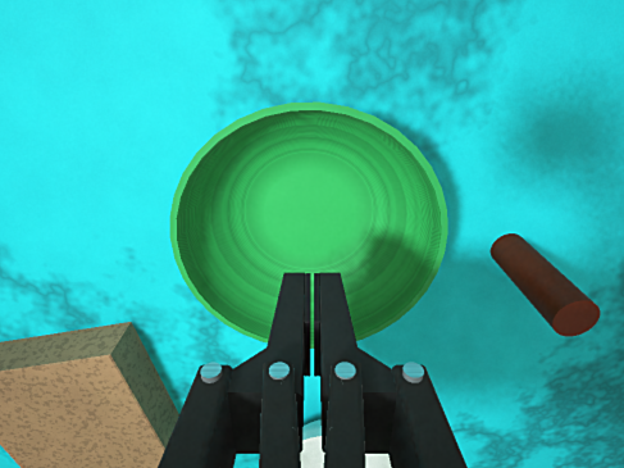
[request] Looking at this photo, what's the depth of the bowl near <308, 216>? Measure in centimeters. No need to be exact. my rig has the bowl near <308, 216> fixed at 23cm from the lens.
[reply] 23cm
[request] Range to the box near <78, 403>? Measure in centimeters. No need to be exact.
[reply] about 26cm
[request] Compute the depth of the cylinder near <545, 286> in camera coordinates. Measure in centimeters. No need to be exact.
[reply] about 20cm
